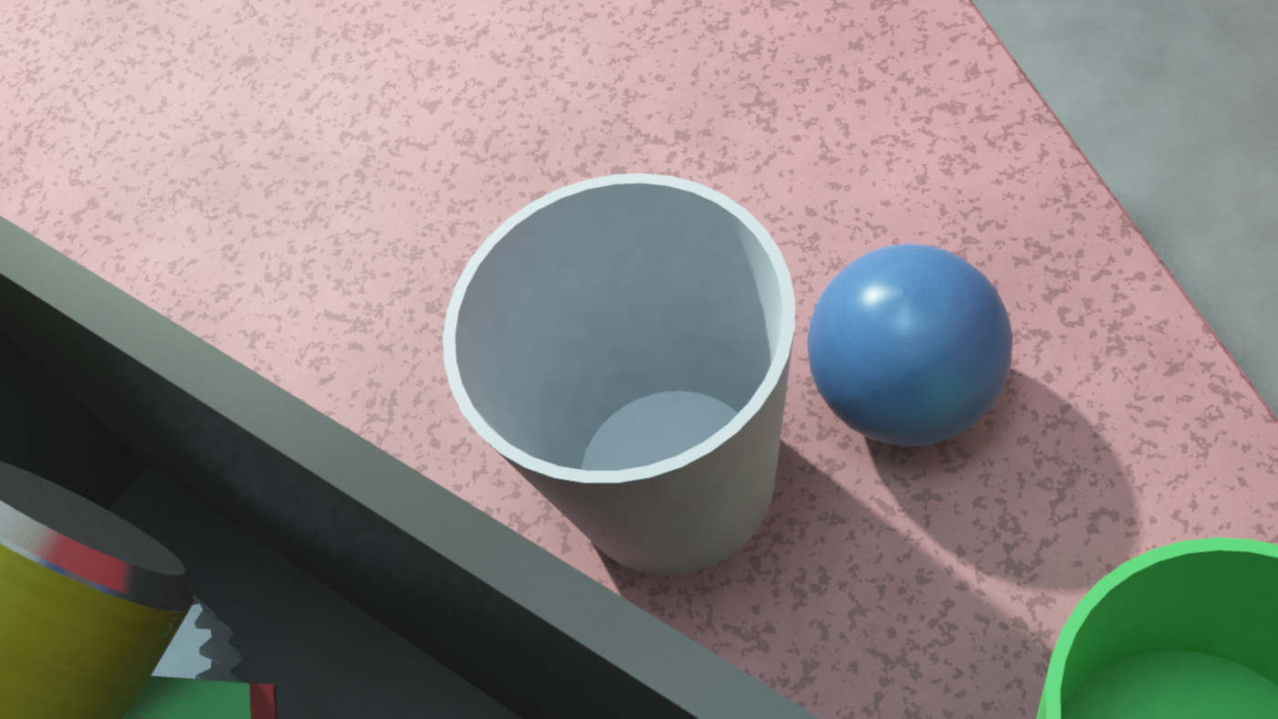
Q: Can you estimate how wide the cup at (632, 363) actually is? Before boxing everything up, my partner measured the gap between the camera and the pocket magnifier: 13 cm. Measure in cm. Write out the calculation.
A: Depth: about 38.5 cm
Edge pixels: (505, 221), (775, 476)
Span in the image = sqrt((775 - 505)^2 + (476 - 221)^2) = 371 px
Focal length: about 1470 px
Actual span = depth * span in the image / focal length = 38.5 * 371 / 1470 = 9.7 cm
